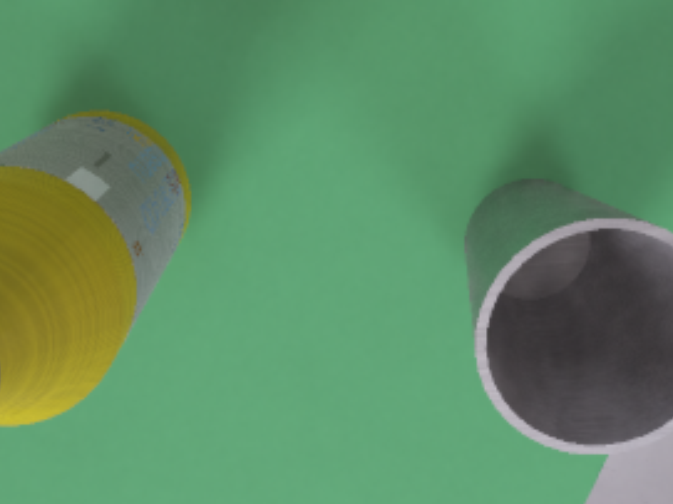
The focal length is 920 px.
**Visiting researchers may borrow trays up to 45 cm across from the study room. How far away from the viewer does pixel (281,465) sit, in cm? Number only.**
37

